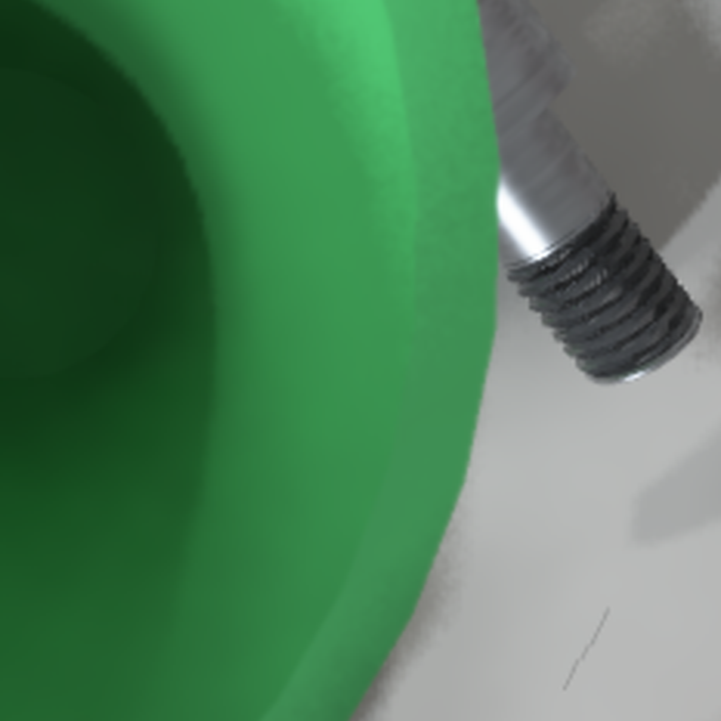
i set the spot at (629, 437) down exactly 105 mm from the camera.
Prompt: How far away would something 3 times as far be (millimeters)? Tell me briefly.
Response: That comes to 315 mm.

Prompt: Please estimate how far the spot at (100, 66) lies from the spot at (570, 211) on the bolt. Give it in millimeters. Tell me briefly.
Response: Straight line: 43 mm.

